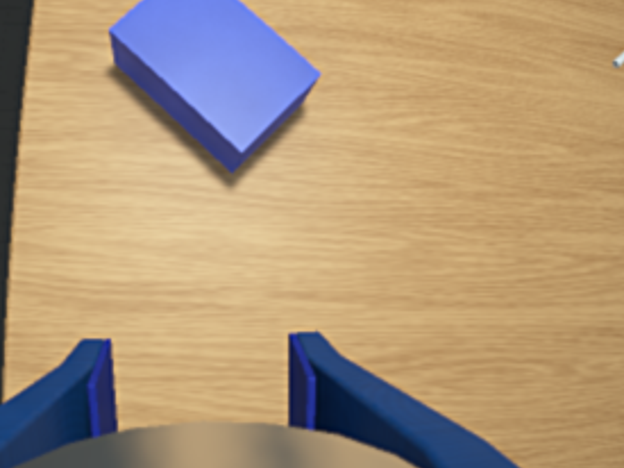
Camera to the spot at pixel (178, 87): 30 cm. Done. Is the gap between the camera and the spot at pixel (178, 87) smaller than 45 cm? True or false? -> true
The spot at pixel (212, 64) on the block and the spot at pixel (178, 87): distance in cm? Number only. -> 2
